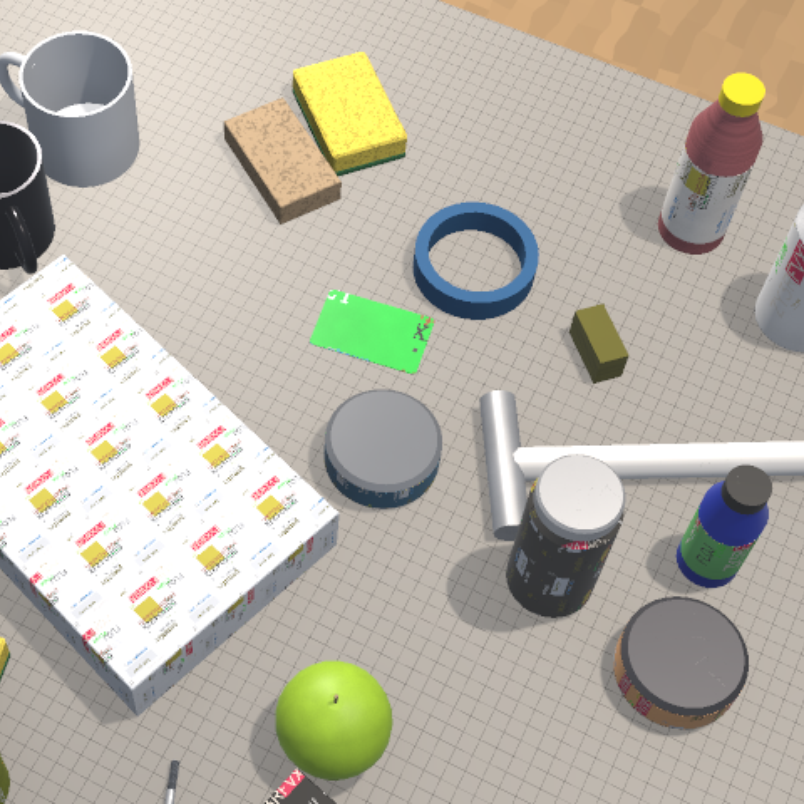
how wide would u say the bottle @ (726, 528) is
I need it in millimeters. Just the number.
43
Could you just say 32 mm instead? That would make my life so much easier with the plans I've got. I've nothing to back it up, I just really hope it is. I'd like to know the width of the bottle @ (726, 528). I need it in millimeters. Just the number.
43
